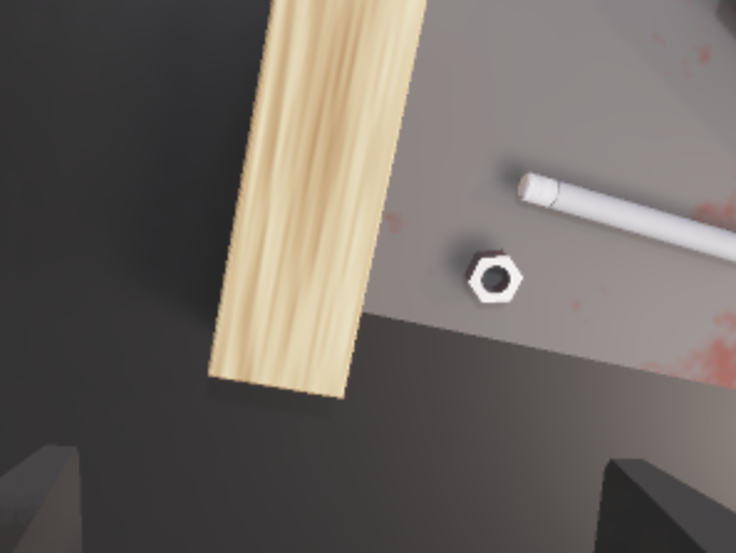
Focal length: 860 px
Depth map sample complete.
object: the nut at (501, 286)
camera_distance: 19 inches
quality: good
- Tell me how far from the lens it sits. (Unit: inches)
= 19
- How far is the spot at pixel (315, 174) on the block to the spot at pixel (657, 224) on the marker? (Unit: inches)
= 7.5
